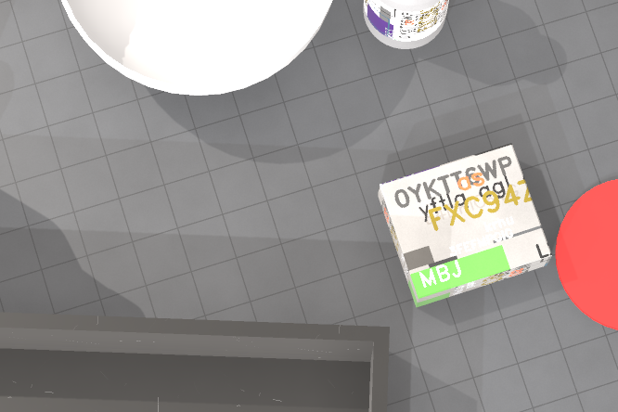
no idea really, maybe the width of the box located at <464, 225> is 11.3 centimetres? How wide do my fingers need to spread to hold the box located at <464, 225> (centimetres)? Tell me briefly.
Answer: Approximately 8.8 centimetres.
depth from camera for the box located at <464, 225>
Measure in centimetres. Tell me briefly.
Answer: 108.7 centimetres.
